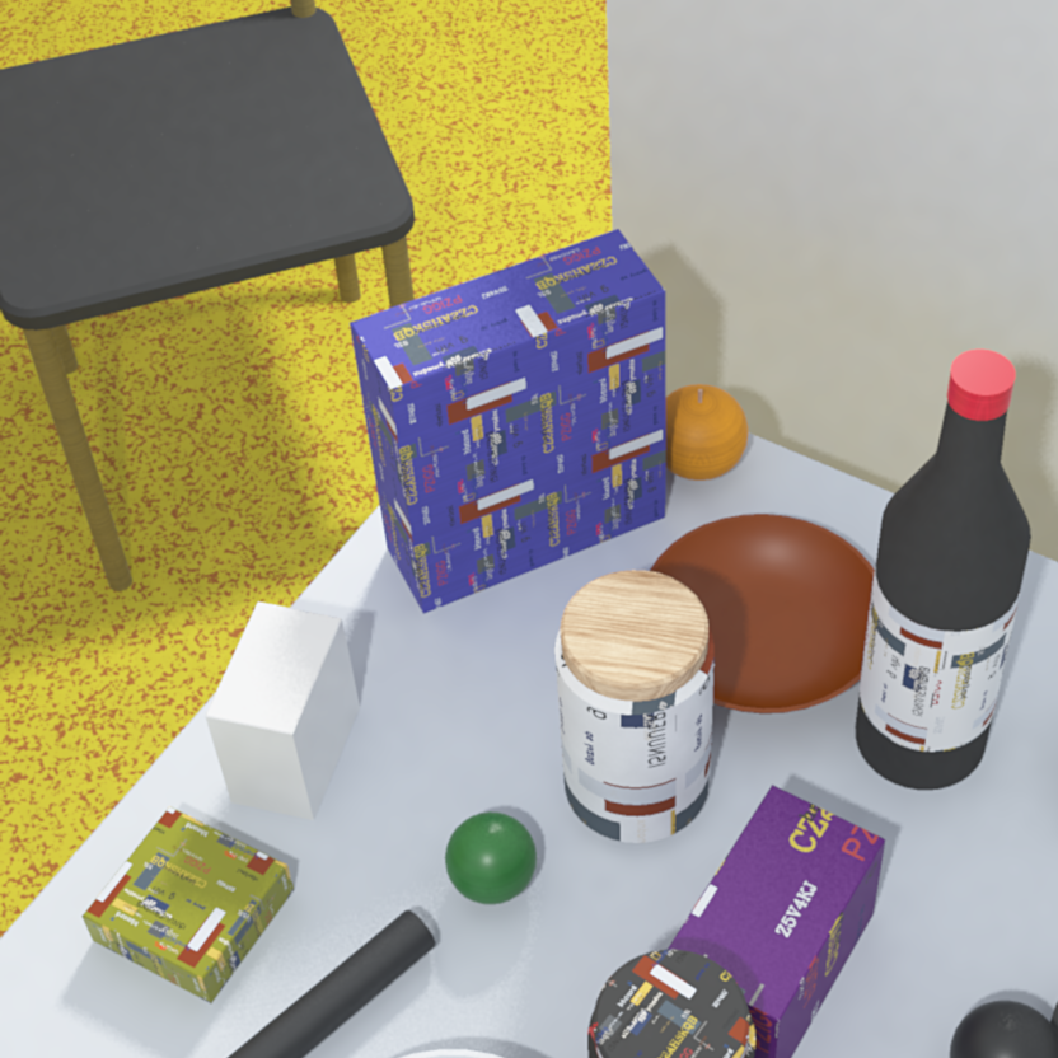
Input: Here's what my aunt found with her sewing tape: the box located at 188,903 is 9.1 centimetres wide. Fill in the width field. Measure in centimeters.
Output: 9.1
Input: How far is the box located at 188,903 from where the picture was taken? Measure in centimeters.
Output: 117.3
